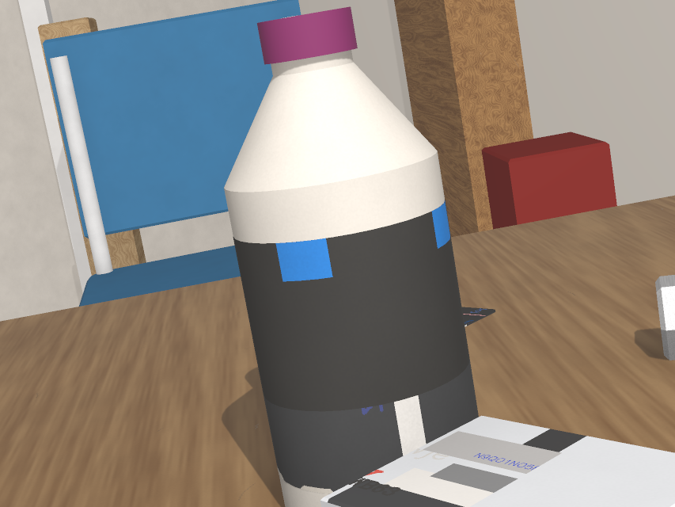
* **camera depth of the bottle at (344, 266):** 35 cm
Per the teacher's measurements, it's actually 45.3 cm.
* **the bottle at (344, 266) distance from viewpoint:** 45.3 cm
